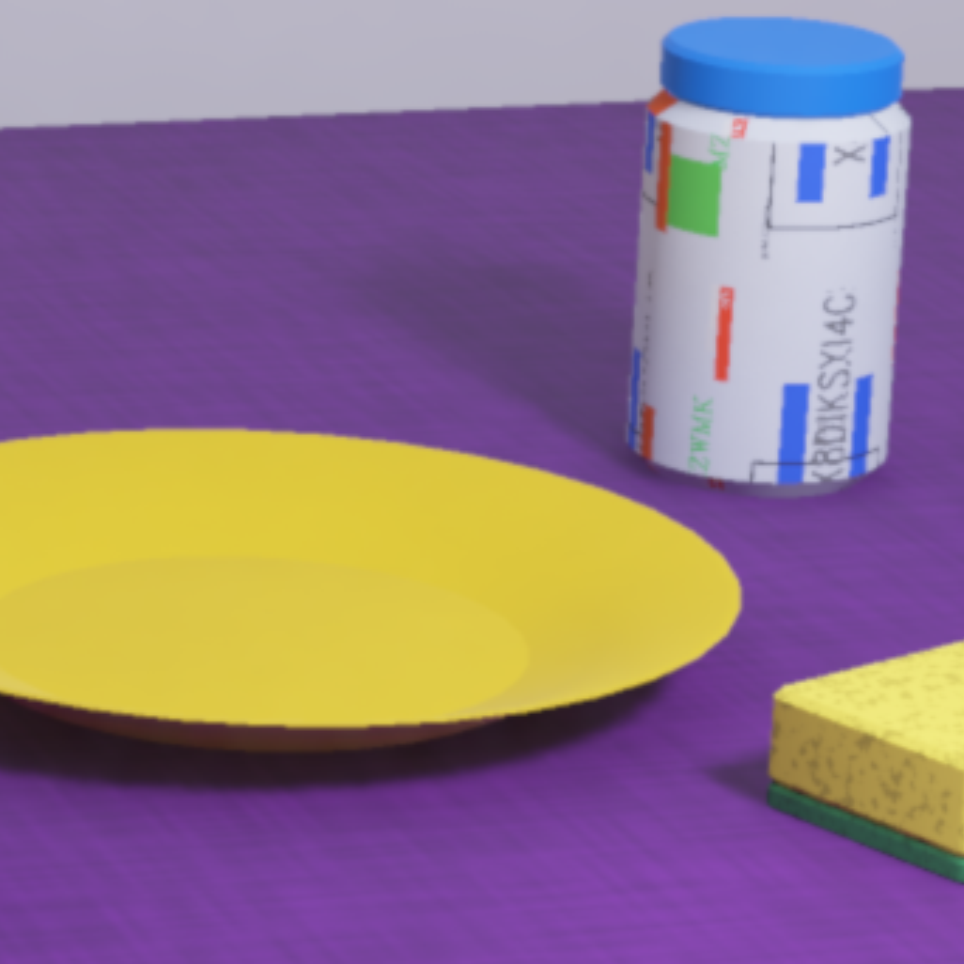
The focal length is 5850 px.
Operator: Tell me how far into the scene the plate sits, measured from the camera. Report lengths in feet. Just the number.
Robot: 4.9
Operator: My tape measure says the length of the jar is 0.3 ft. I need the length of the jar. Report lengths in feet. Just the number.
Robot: 0.3
